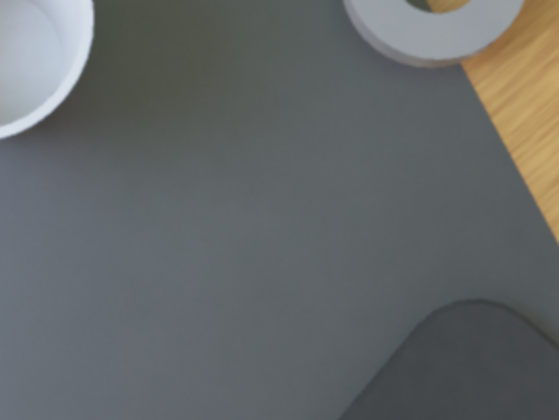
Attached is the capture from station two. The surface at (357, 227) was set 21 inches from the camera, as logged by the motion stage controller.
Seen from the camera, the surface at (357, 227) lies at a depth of 21 inches.
